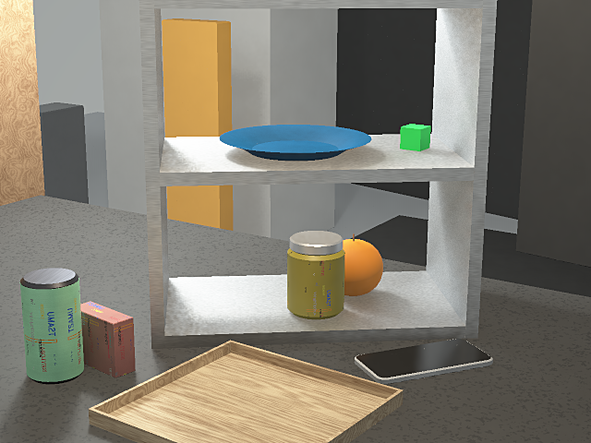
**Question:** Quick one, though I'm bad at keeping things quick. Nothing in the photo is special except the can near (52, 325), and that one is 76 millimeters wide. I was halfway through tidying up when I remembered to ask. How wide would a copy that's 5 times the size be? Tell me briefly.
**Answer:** It works out to 380 millimeters.

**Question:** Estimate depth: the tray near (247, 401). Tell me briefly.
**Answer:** The depth at the tray near (247, 401) is 1283 millimeters.

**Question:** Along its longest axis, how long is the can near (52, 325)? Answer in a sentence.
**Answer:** The longest visible dimension of the can near (52, 325) is 152 millimeters.

